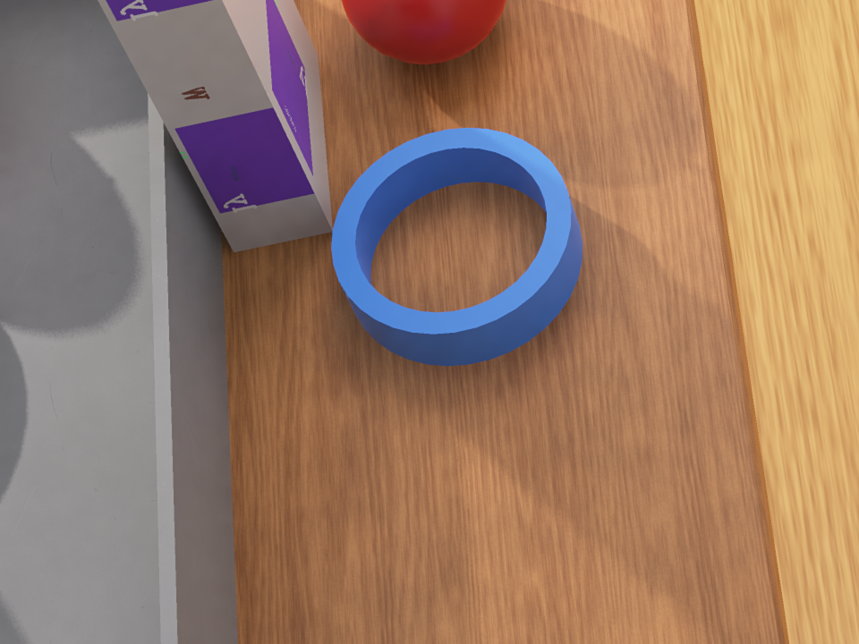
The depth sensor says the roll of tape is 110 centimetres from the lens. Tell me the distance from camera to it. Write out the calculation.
Depth = 110.0 cm (your figure)
No estimate is needed, so the answer is 110.0 cm.
